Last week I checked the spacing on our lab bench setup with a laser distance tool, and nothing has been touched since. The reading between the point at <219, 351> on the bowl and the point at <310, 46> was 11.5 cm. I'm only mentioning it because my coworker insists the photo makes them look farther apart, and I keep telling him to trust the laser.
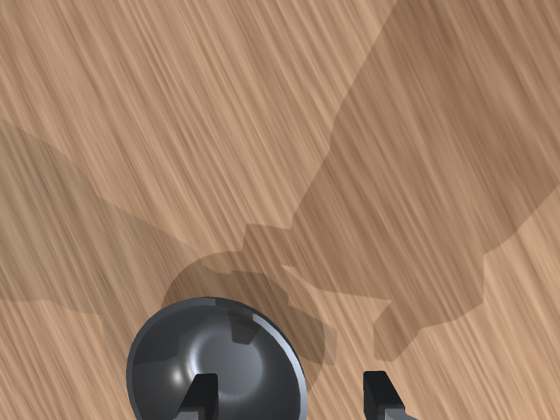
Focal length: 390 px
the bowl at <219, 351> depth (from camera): 15 cm
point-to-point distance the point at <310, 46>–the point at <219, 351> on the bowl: 11.5 cm
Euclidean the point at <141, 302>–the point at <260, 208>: 6.3 cm
